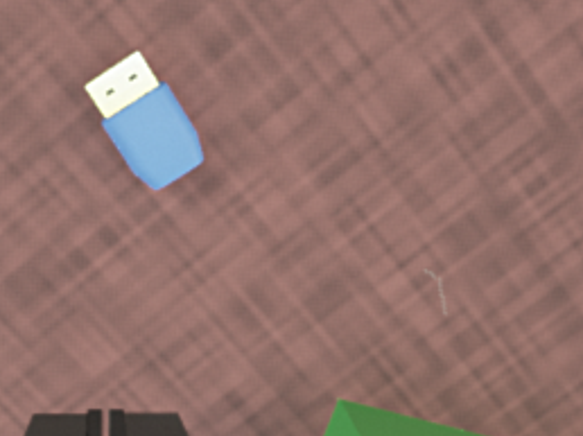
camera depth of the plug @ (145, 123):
20 centimetres.
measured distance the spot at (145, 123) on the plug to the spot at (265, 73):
3.2 centimetres.
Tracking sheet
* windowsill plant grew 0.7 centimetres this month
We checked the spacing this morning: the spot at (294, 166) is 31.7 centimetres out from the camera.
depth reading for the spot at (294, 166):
31.7 centimetres.
